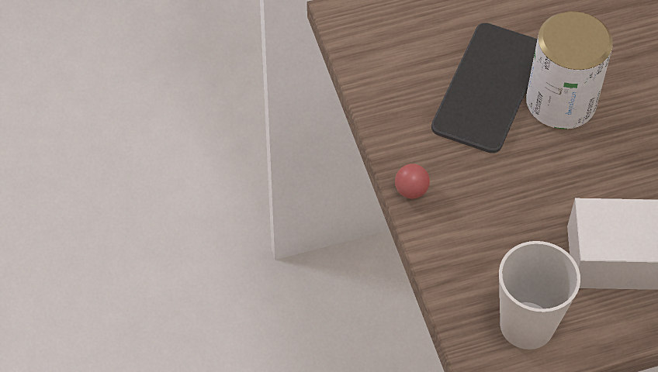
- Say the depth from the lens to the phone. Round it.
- About 1.6 metres from the camera.
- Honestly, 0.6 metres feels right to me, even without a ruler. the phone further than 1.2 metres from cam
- yes
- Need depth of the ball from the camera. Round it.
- I'd estimate 1.5 metres.
